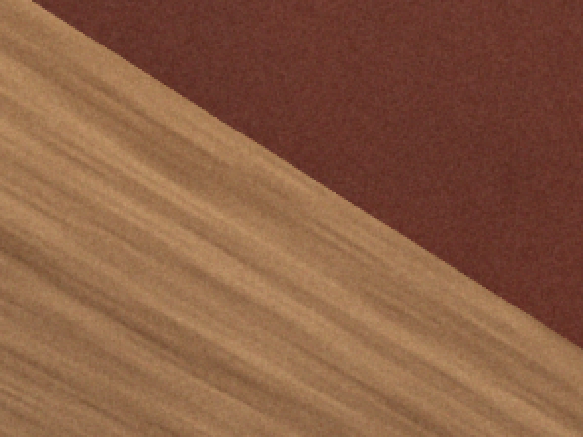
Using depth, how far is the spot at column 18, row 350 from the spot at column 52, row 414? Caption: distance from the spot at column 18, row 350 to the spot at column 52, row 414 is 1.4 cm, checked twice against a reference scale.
1.4 cm

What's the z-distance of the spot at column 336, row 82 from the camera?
~16.8 cm

